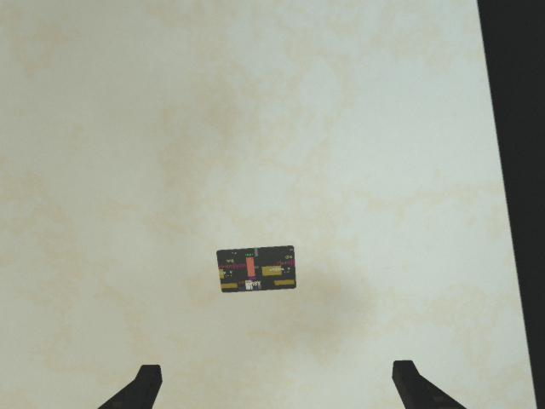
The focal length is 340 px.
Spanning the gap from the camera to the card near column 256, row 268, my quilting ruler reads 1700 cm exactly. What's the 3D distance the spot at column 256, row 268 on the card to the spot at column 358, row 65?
~23.3 cm

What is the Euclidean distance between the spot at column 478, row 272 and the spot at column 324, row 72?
~27.8 cm

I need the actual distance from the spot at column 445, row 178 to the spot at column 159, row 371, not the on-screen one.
~31.6 cm

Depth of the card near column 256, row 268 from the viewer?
It looks closer to 38.1 cm, so I'd double-check that 1700 cm.

